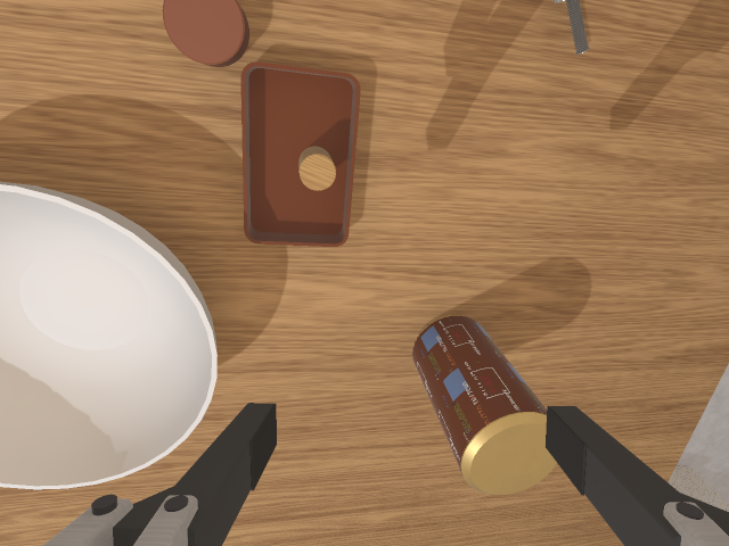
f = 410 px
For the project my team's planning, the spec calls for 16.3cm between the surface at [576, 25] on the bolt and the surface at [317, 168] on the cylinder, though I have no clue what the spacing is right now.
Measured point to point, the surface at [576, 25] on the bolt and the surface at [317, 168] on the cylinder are 18.6cm apart.
